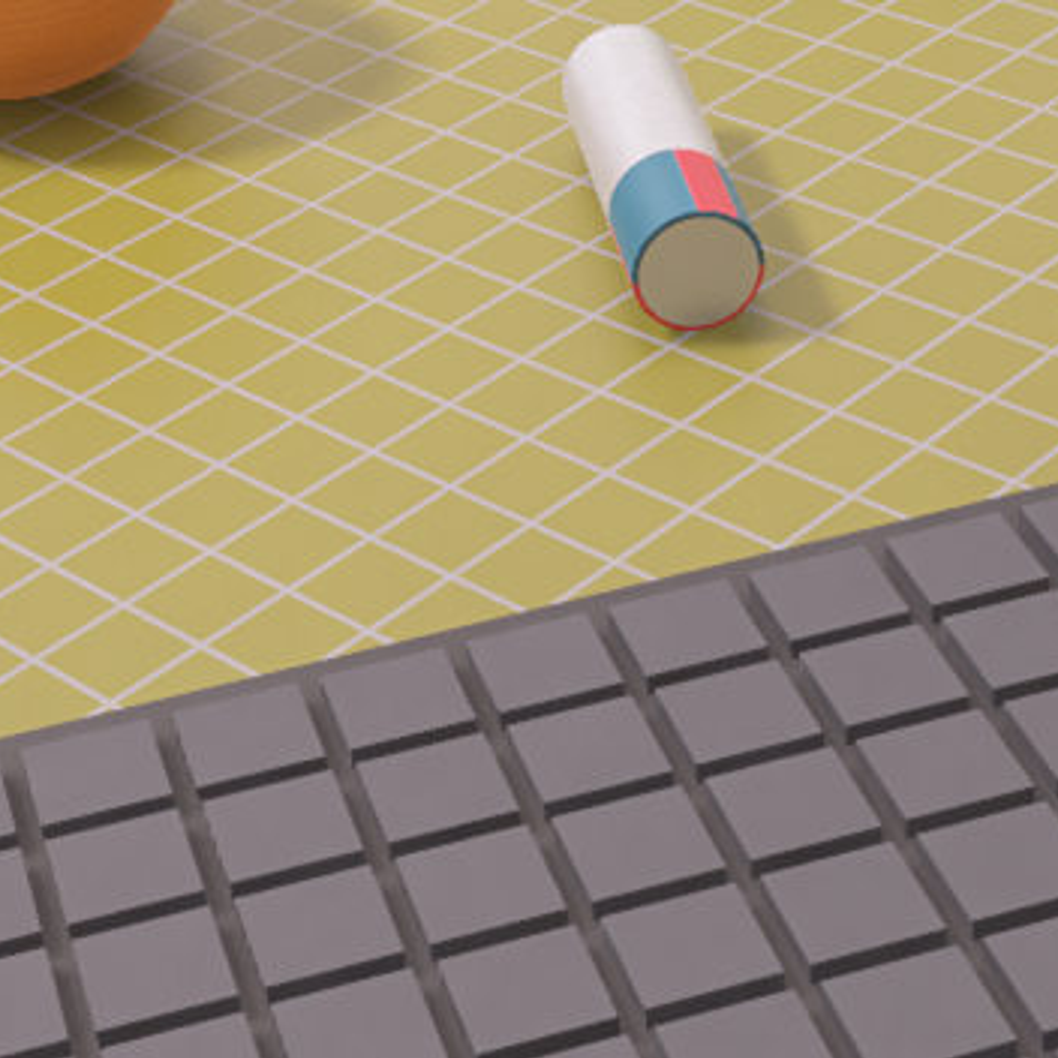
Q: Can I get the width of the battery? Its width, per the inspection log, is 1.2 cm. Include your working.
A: Physical size = 1.2 cm (your figure)
Answer: 1.2 cm
